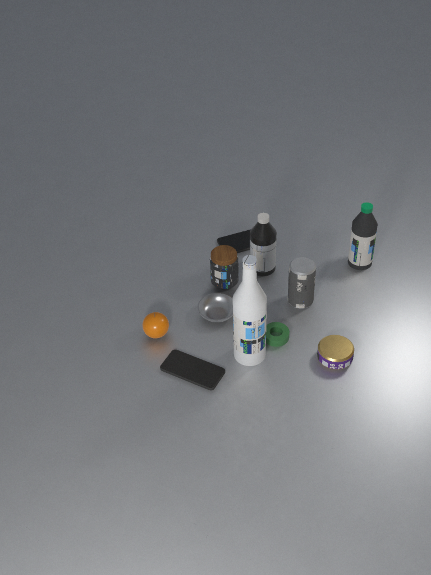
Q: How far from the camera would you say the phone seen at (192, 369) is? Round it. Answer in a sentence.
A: The phone seen at (192, 369) has a depth from the camera of 1.8m.
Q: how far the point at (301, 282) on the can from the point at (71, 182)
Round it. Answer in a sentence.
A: Measured in 3D, the distance from the point at (301, 282) on the can to the point at (71, 182) is 0.9m.
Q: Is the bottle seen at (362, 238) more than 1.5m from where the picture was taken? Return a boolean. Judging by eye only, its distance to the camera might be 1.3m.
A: True
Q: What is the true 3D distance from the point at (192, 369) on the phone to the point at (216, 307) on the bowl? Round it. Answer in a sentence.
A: A string stretched from the point at (192, 369) on the phone to the point at (216, 307) on the bowl would measure 0.2m.
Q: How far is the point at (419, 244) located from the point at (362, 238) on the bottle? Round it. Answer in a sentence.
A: In the real scene, the point at (362, 238) on the bottle and the point at (419, 244) are separated by 0.2m, point to point.
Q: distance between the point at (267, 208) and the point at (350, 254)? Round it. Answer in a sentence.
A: Measured in 3D, the distance from the point at (267, 208) to the point at (350, 254) is 0.3m.
